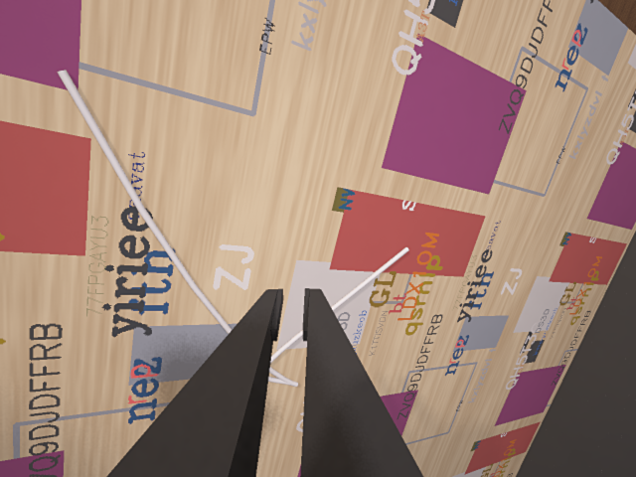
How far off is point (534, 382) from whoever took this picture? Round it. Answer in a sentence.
Relative to the camera, point (534, 382) sits at a depth of 50 centimetres.
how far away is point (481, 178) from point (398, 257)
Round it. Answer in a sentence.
The 3D distance between point (398, 257) and point (481, 178) comes to 12 centimetres.
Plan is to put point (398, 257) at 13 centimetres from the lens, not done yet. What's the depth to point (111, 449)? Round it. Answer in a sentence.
The distance between the lens and point (111, 449) is 24 centimetres.
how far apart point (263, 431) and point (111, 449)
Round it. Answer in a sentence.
The direct distance between point (263, 431) and point (111, 449) works out to 12 centimetres.
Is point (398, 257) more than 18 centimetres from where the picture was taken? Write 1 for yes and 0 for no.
1
